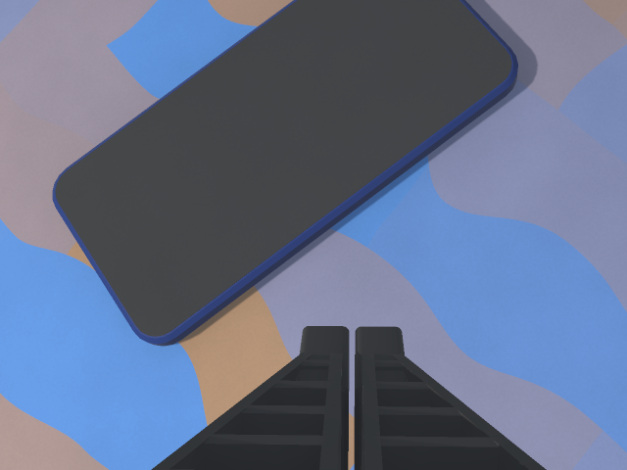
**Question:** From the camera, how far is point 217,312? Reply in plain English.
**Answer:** Depth: 252 millimetres.

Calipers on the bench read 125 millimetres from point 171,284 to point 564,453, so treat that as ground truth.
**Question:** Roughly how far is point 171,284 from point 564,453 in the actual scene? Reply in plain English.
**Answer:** Using the given value, 125 millimetres.

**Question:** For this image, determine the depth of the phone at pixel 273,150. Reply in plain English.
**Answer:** That's 254 millimetres.

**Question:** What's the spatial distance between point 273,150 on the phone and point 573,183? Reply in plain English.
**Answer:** Straight line: 93 millimetres.

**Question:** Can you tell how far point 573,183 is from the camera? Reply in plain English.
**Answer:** The camera is 241 millimetres from point 573,183.

